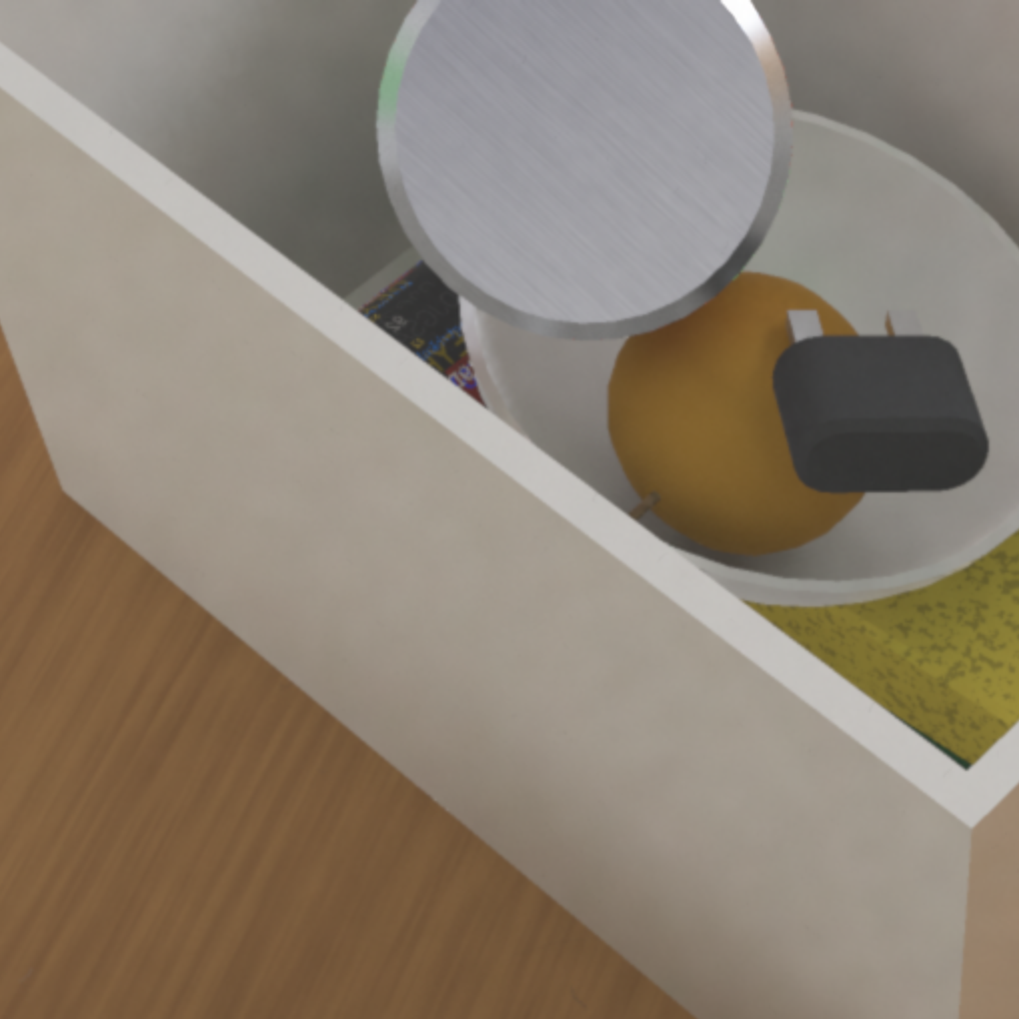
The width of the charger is 1.6 in.
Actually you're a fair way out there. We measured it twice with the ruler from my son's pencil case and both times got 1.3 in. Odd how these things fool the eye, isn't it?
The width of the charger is 1.3 in.
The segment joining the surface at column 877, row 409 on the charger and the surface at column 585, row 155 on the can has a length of 2.6 in.
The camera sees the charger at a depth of 19 in.
